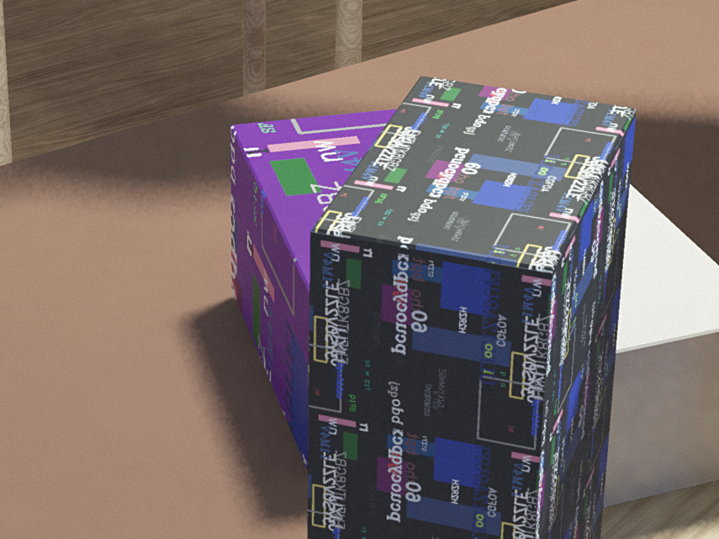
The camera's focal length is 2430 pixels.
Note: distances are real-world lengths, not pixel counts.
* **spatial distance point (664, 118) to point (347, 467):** 0.477 m
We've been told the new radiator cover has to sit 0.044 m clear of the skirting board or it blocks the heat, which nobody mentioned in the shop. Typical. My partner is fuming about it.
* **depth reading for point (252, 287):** 0.891 m
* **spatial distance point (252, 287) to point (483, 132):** 0.251 m
